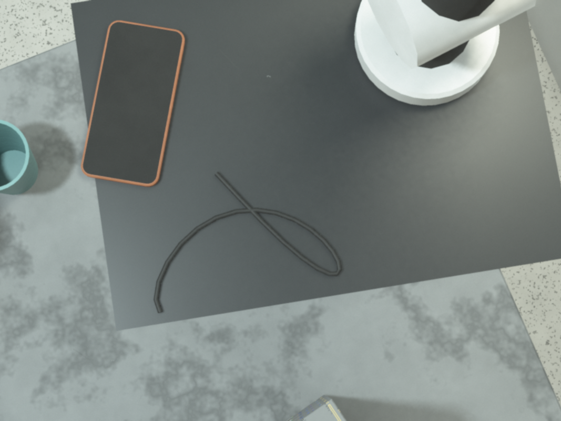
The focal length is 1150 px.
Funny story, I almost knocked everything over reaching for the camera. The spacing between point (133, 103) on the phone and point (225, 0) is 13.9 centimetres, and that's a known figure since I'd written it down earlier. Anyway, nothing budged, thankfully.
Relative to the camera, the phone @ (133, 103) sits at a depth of 112 centimetres.
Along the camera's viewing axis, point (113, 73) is 112.5 centimetres out.
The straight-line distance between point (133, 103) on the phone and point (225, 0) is 13.9 centimetres.
